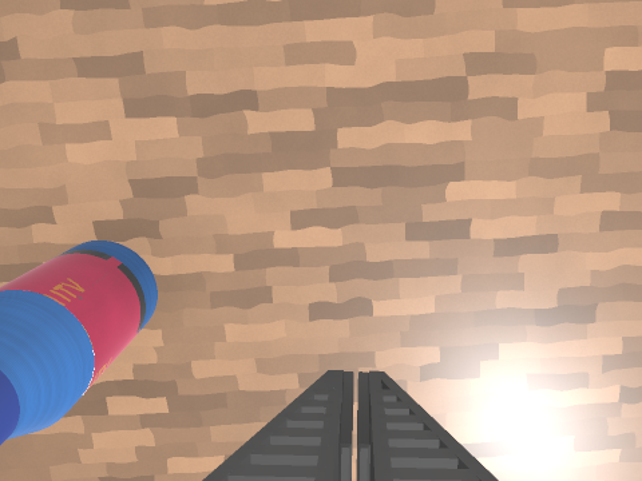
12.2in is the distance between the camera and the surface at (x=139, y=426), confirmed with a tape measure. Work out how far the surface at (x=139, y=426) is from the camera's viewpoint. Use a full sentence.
Along the camera's viewing axis, the surface at (x=139, y=426) is 12.2in out.

